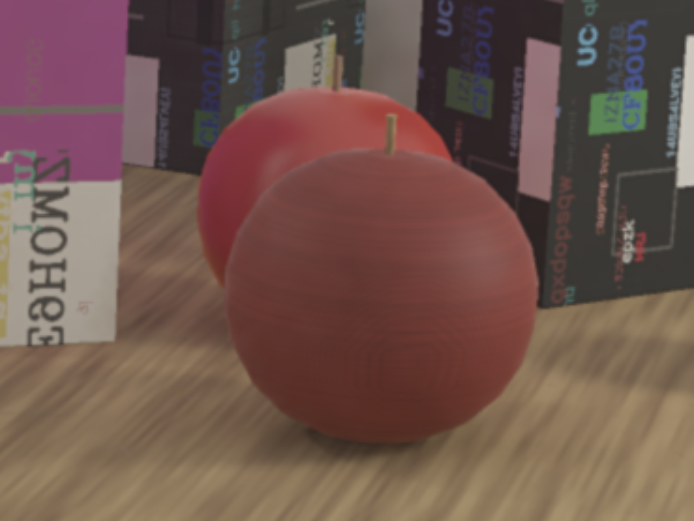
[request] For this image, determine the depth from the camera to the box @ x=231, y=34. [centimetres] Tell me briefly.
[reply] Somewhere near 119.1 cm.
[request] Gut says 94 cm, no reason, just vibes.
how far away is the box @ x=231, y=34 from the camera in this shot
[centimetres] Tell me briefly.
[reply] About 119.1 cm from the camera.
